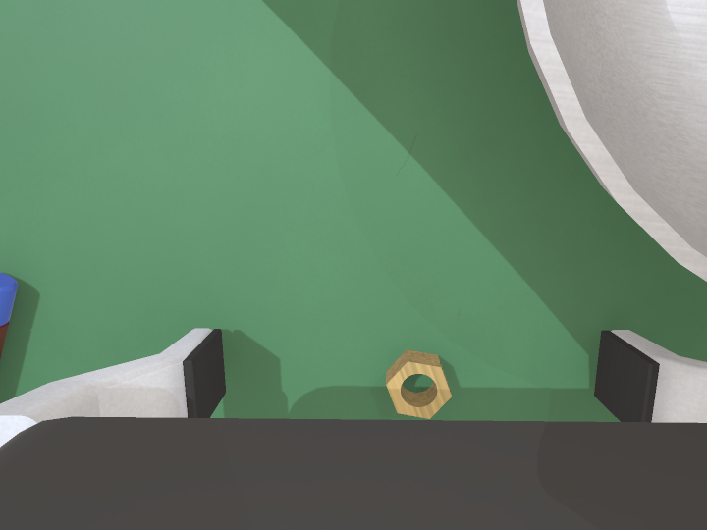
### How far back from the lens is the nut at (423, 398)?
13 centimetres

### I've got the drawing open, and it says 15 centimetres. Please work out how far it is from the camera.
15 centimetres

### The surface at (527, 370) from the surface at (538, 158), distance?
6.9 centimetres

